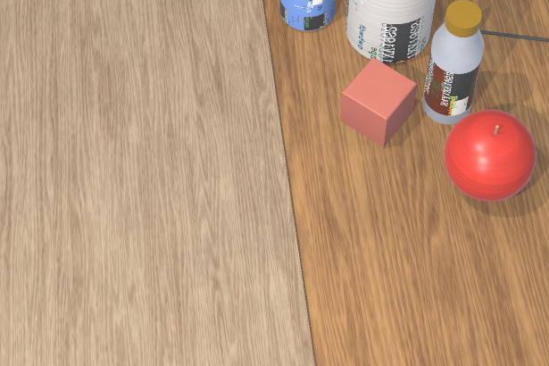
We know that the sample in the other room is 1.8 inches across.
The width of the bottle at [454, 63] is 1.7 inches.
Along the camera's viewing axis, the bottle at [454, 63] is 40.1 inches out.
